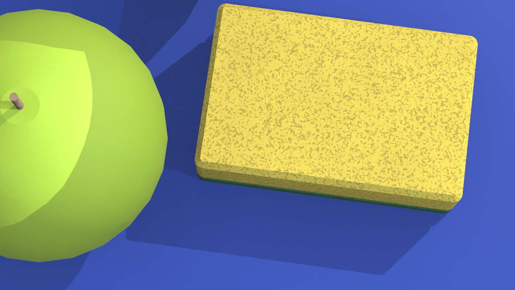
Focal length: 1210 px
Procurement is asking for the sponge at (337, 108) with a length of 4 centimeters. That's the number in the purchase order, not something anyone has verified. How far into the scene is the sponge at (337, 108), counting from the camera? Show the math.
True size ≈ 9.3 cm
Opposite edges: (205, 91), (469, 126)
Apparent size = √((469 − 205)² + (126 − 91)²) = 266 px
Distance = focal length × true size ÷ apparent size = 1210 × 9.3 ÷ 266 = 42.3 cm
